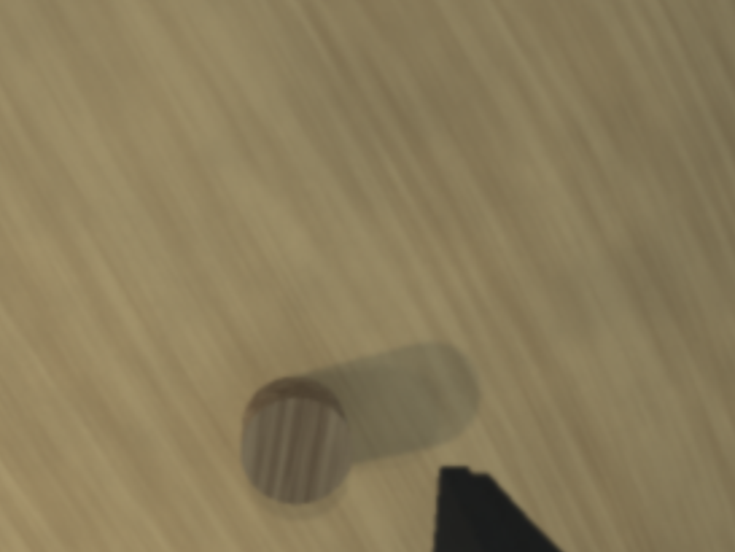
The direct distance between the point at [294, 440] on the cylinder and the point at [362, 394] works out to 3.1 cm.
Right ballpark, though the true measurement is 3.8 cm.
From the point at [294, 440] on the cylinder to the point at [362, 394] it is 3.8 cm.
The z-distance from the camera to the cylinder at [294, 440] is 28.4 cm.
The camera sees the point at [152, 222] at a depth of 29.6 cm.
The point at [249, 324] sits 30.5 cm from the camera.
